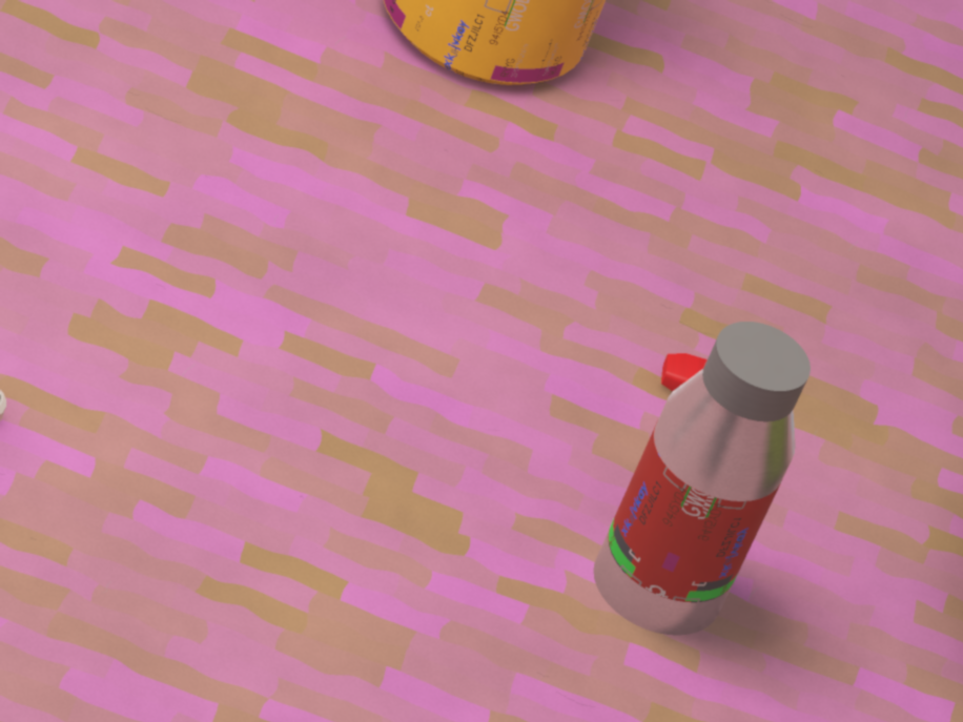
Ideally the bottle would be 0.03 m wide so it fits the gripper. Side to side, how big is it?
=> 0.04 m.
